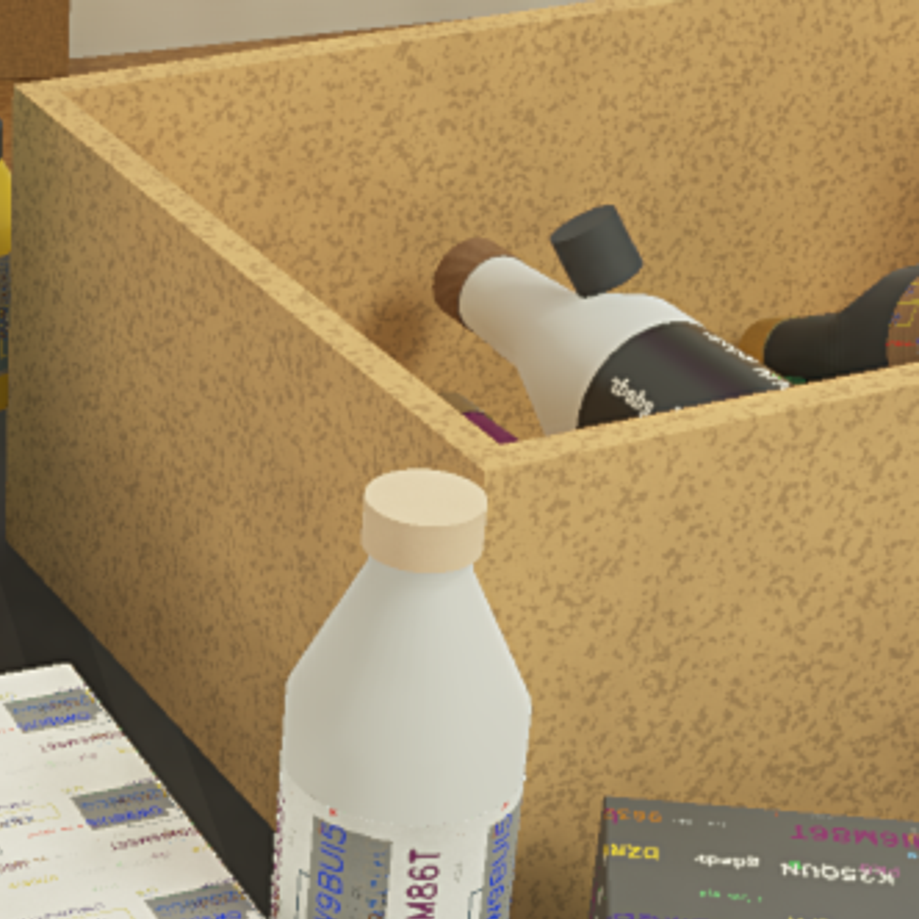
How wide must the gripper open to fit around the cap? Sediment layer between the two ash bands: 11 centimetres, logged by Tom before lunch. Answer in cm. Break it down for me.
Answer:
Depth ~ 110.2 cm
Opposite edges: (563, 268), (628, 236)
Apparent size = sqrt((628 - 563)**2 + (268 - 236)**2) = 72 px
Focal length ~ 3390 px
Real size = depth * apparent size / focal length = 110.2 * 72 / 3390 = 2.3 cm
